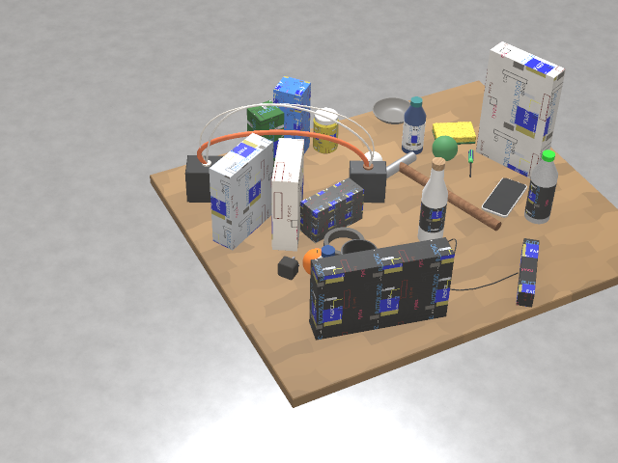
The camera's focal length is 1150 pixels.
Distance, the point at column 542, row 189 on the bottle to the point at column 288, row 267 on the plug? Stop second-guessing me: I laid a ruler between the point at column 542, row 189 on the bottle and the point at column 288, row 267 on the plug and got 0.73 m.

0.73 m

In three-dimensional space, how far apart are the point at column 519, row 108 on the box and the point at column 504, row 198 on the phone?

0.26 m

